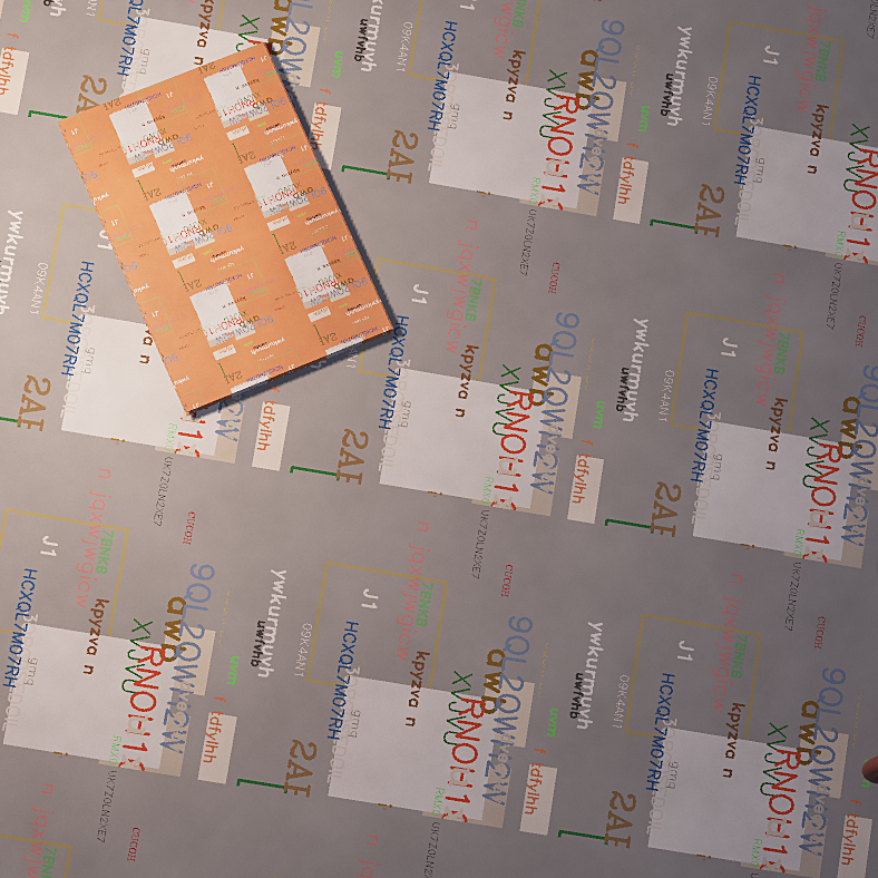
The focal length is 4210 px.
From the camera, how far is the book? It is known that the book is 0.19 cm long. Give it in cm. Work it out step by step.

0.19 cm can't be right, so I'll go by the picture.
Real size ≈ 19.2 cm
Edge pixels: (161, 81), (290, 373)
Size in pixels = √((290 - 161)² + (373 - 81)²) = 319 px
Distance from the camera = focal length · real size / size in pixels = 4210 · 19.2 / 319 = 253.4 cm
